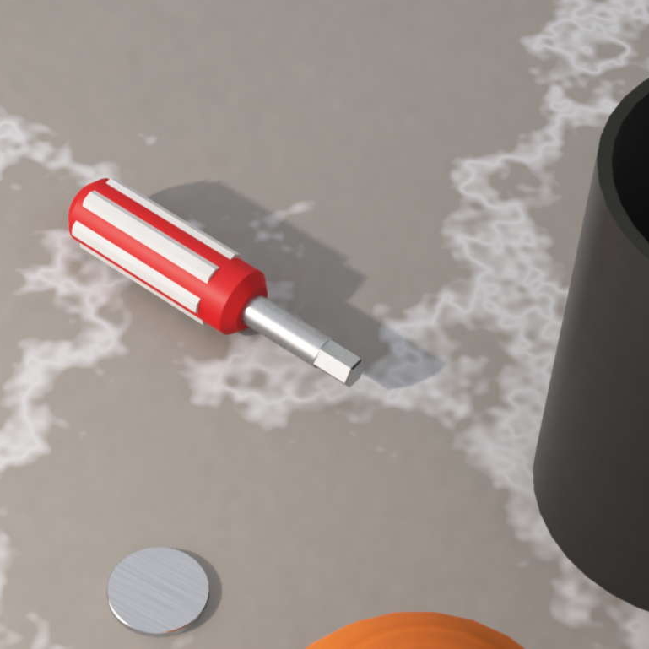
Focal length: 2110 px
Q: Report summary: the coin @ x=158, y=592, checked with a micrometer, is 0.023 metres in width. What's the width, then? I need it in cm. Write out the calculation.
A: Actual size = 2.3 cm (as stated)
No estimate is needed, so the answer is 2.3 cm.
